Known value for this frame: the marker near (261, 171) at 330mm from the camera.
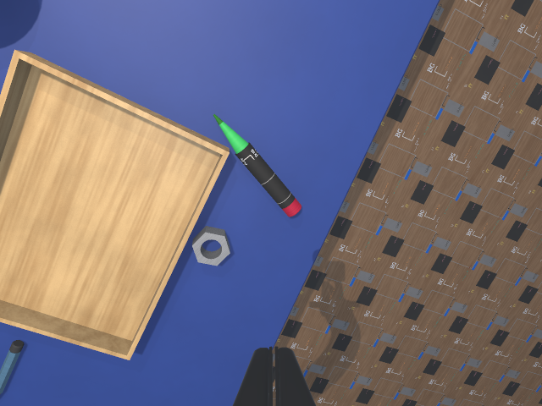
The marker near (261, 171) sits 330mm from the camera.
